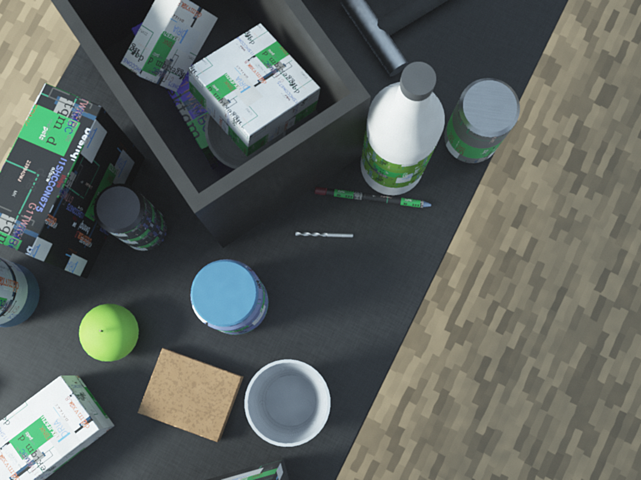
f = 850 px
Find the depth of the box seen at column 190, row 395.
962 millimetres.

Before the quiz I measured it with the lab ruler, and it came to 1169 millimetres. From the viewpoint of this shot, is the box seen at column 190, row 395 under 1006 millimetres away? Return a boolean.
False

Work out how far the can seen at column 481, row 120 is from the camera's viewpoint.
1103 millimetres.

